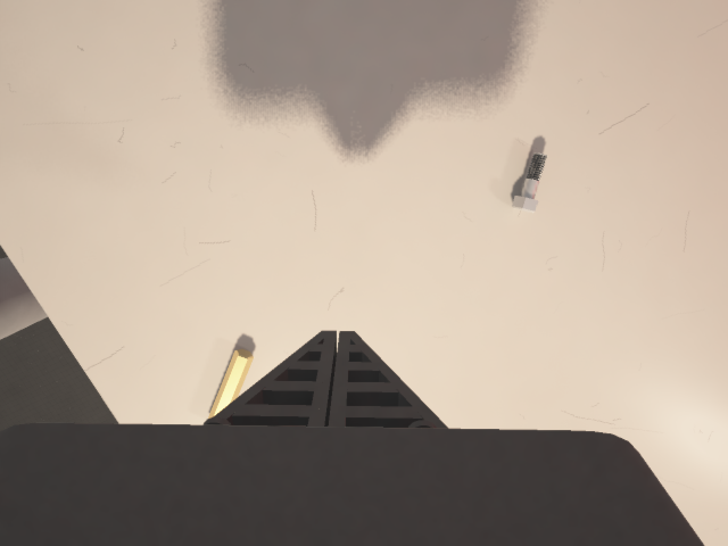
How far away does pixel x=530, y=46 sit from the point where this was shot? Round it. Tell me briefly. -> Looks like 0.17 m.
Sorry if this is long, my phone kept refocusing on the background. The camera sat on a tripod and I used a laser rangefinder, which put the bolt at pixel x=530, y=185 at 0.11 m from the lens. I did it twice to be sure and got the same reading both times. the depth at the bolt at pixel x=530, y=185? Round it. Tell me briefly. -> According to the information above, 0.11 m.
